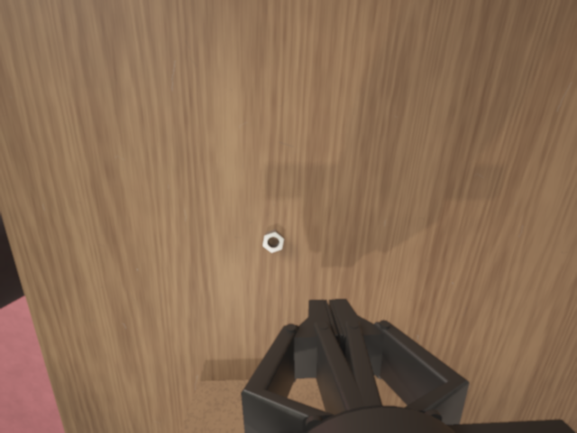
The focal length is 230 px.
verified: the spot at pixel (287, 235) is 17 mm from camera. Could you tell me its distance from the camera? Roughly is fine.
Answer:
Roughly 17 cm. The 17 mm figure must have the wrong number or unit.
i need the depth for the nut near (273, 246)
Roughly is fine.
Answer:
Its depth is about 16 cm.
